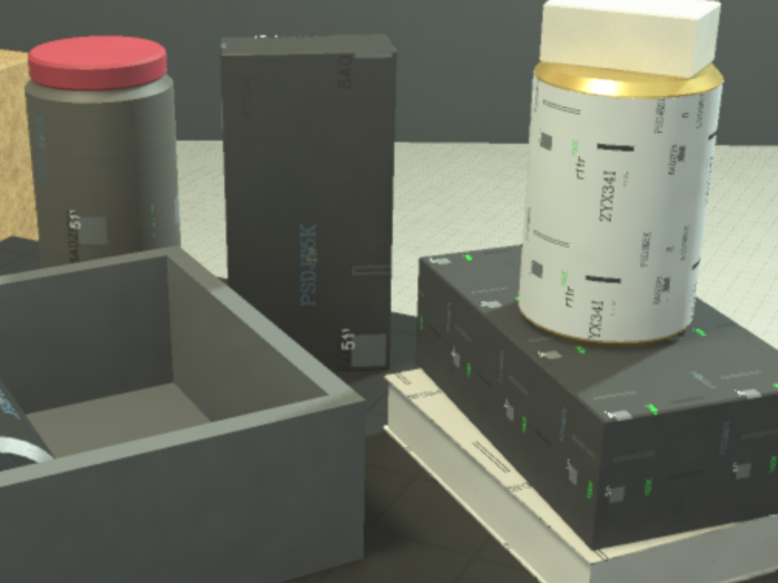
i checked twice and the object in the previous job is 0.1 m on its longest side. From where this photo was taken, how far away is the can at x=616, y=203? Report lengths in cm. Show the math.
Actual size ≈ 7.1 cm
Opposite edges: (526, 197), (705, 209)
Apparent size = √((705 − 526)² + (209 − 197)²) = 179 px
Focal length ≈ 1370 px
Depth = focal length × actual size ÷ apparent size = 1370 × 7.1 ÷ 179 = 54.3 cm
